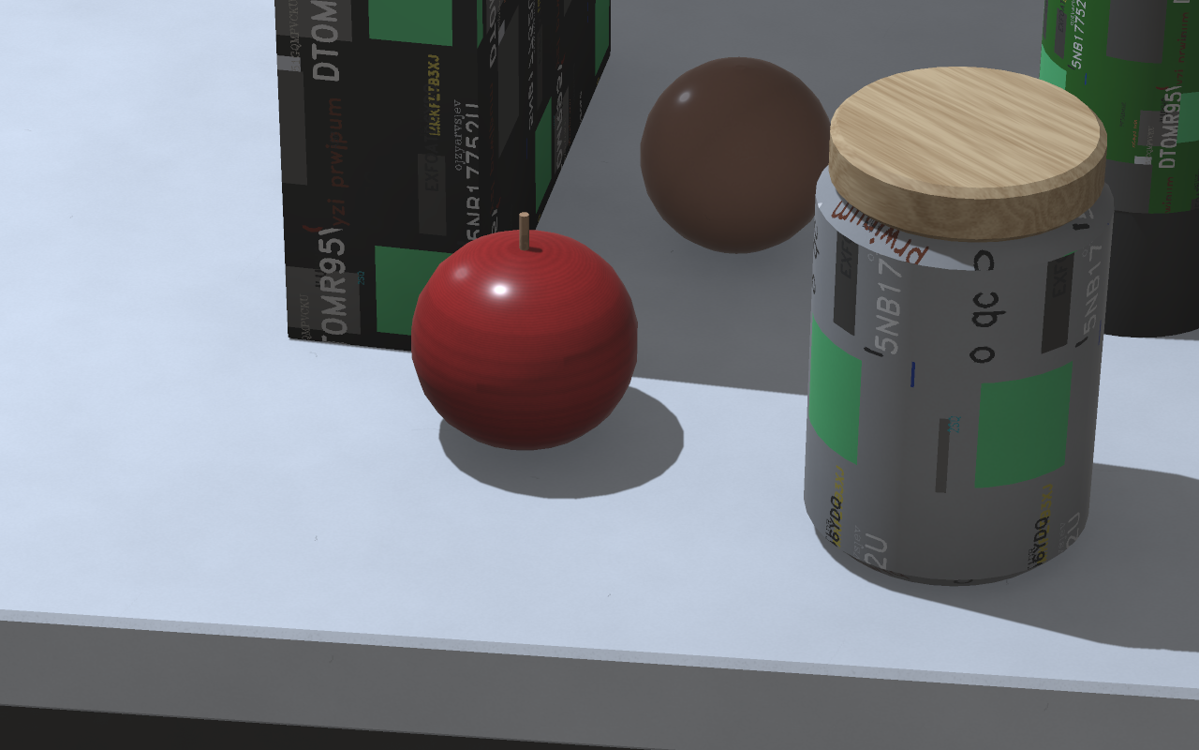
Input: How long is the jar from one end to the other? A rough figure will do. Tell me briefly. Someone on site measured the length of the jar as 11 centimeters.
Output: 11 centimeters.
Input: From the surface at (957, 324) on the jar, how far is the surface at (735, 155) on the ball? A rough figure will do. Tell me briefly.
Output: I get 14 centimeters.
